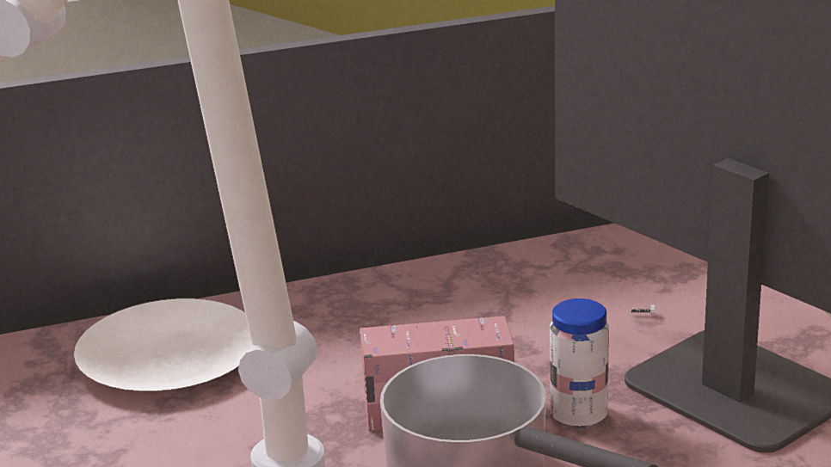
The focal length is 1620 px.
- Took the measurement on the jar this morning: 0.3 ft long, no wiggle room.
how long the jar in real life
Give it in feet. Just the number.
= 0.3
